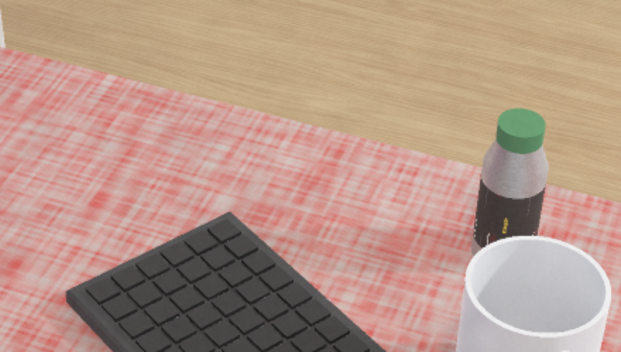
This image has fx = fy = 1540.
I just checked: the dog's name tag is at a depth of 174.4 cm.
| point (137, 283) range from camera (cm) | 98.1 |
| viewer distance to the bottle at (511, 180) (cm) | 97.2 |
